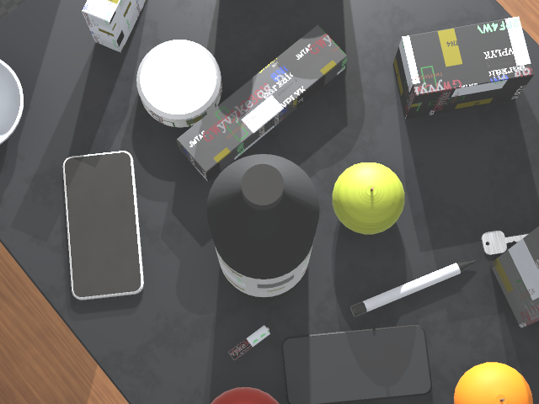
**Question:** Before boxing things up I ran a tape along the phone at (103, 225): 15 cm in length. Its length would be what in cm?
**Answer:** 15 cm

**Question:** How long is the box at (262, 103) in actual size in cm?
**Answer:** 19.3 cm

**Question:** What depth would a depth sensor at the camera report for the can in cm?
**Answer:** 105.5 cm

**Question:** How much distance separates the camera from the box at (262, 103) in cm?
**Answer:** 104.7 cm

